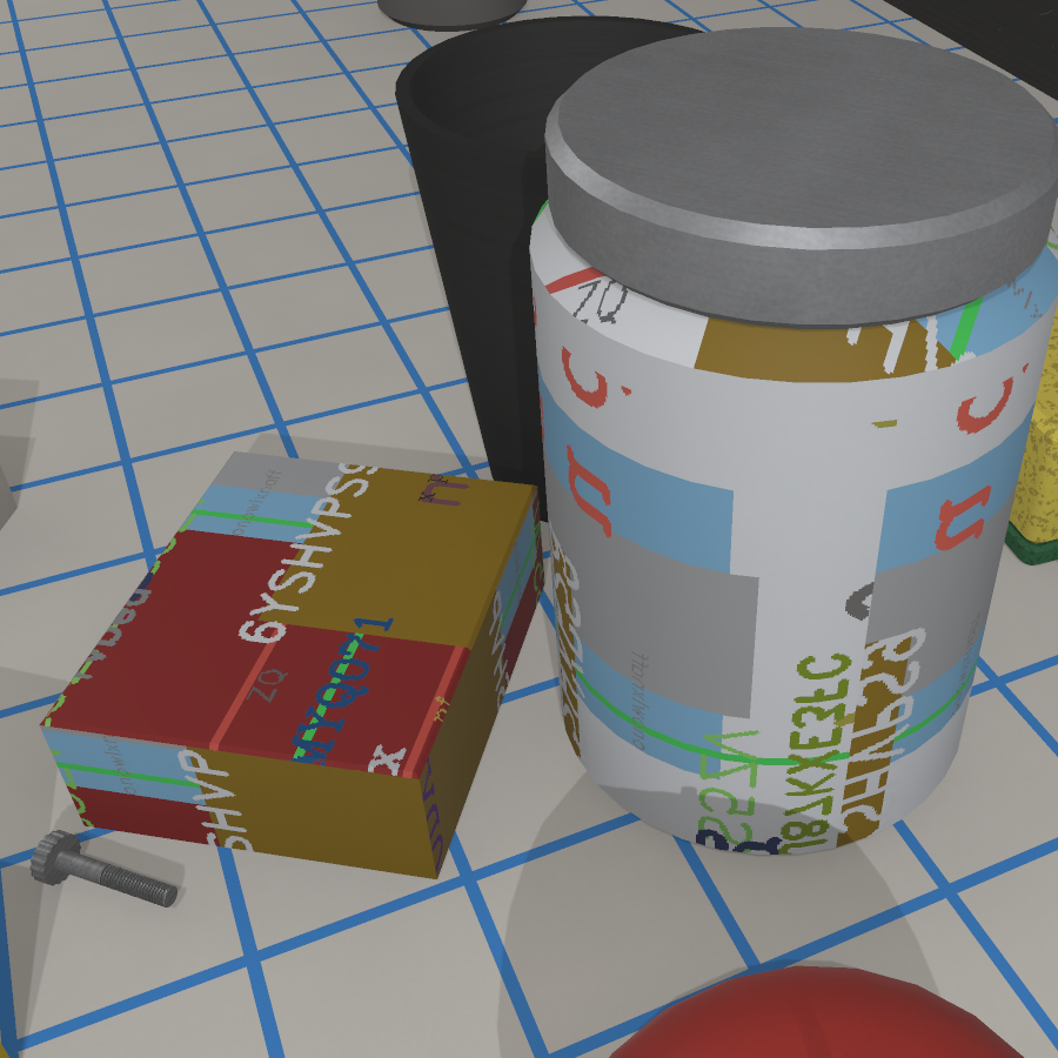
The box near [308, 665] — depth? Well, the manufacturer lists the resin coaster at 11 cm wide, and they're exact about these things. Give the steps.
Actual span ≈ 7.8 cm
Endpoints: (111, 625), (507, 685)
Span in the image = √((507 - 111)² + (685 - 625)²) = 401 px
Focal length ≈ 1320 px
Depth = focal length · actual span / span in the image = 1320 · 7.8 / 401 = 25.7 cm
